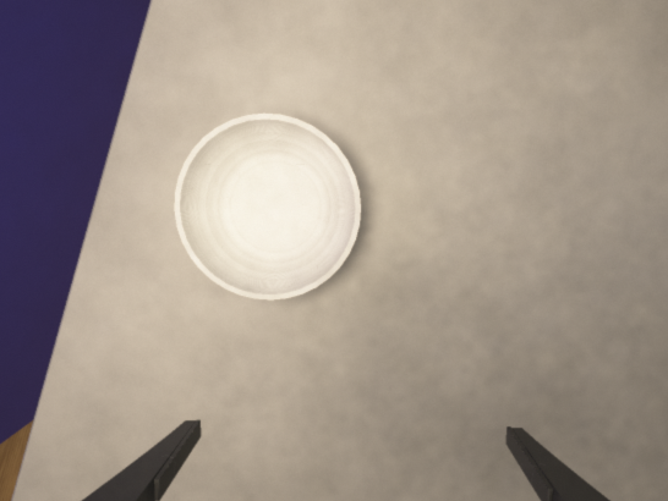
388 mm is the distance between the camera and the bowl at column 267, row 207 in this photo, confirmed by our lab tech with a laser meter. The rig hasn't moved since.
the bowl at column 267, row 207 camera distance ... 388 mm
